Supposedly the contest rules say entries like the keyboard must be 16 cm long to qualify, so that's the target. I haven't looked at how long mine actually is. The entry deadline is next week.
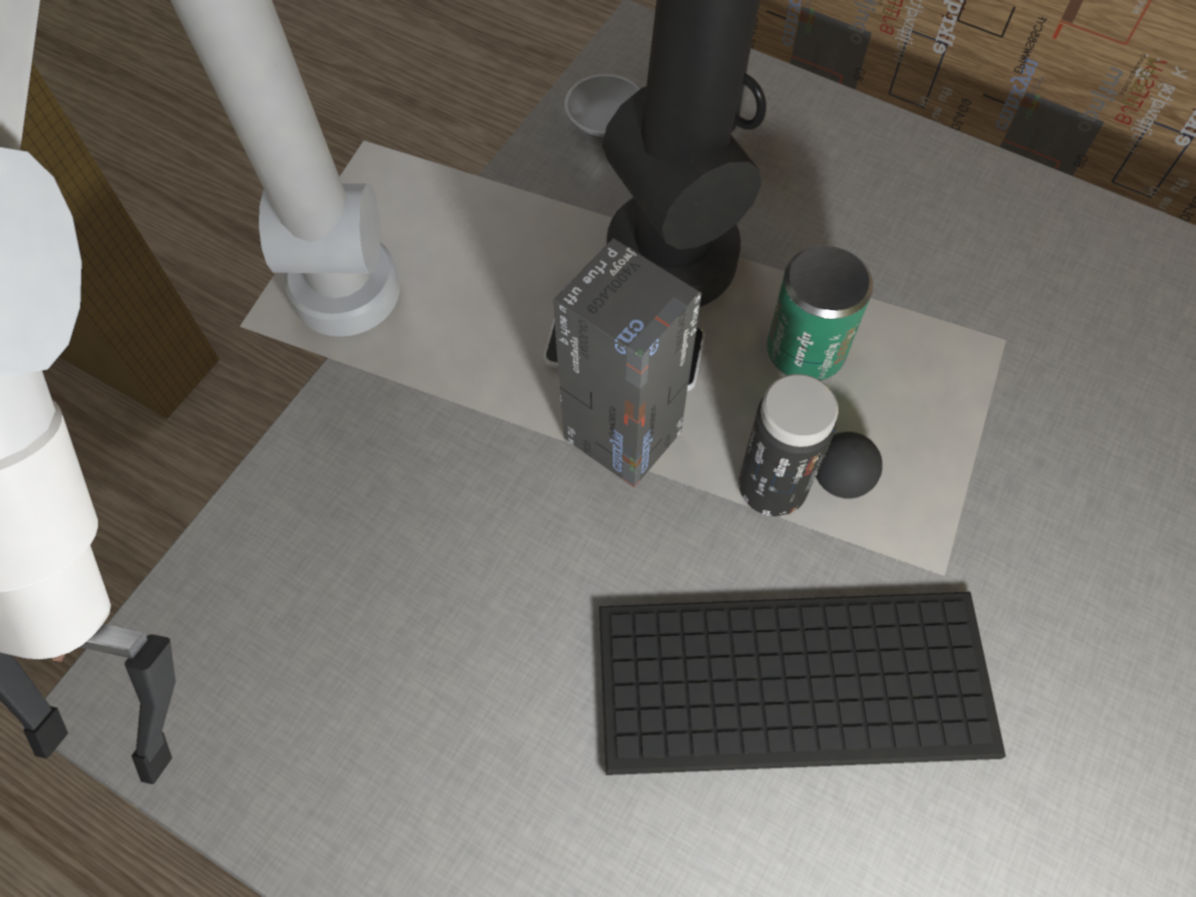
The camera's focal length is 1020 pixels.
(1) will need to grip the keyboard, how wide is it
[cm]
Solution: Something like 13 cm.
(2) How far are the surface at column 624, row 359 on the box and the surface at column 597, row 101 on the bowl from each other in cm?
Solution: It's about 48 cm.
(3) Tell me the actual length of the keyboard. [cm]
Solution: I'd put the keyboard at 30 cm.
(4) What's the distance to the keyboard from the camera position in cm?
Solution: 79 cm from the camera.
